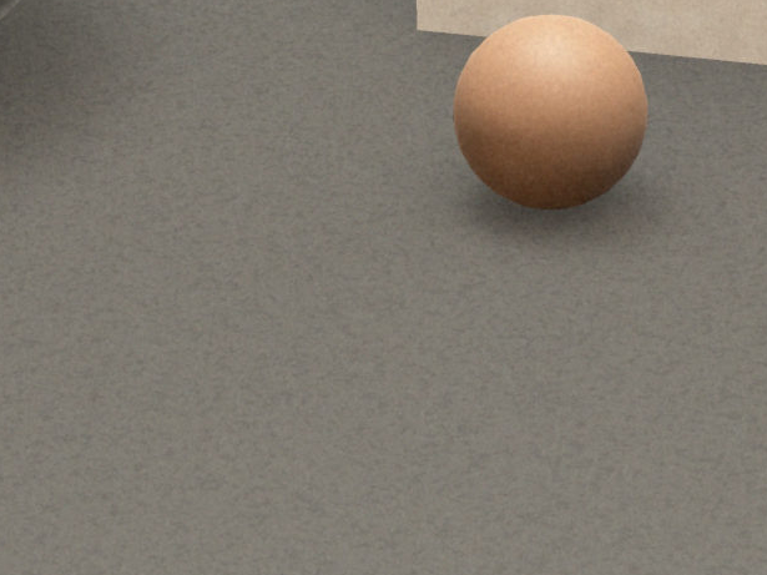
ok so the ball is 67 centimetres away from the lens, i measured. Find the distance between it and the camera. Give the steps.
Depth = 67.0 cm (given)
Answer: 67.0 cm
